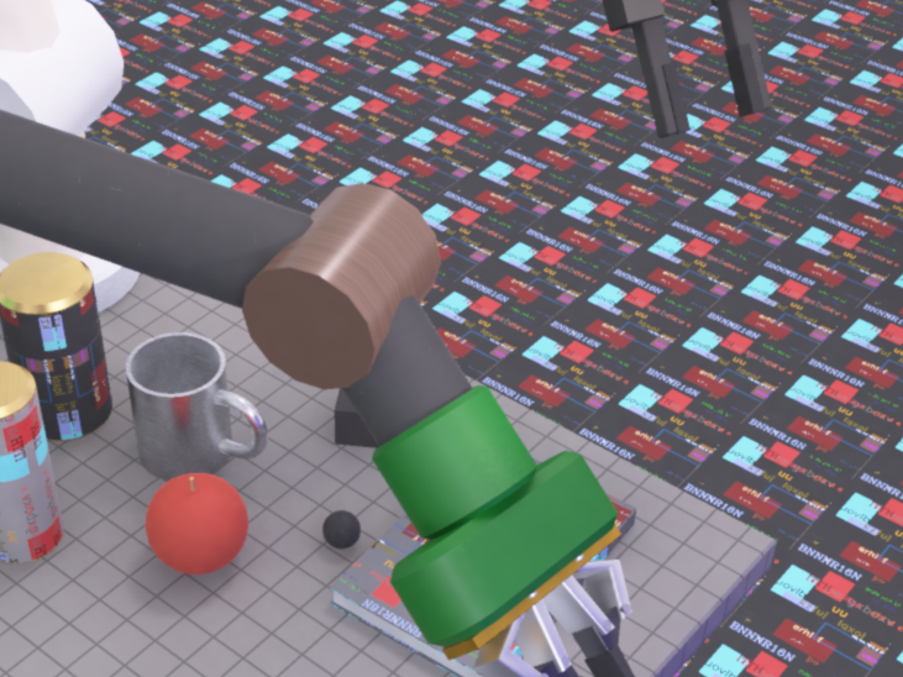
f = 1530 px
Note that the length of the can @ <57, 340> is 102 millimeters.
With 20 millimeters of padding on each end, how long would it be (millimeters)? 142 millimeters.
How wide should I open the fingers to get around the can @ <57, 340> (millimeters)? Approximately 49 millimeters.
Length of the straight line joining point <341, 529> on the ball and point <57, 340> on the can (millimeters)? Approximately 174 millimeters.
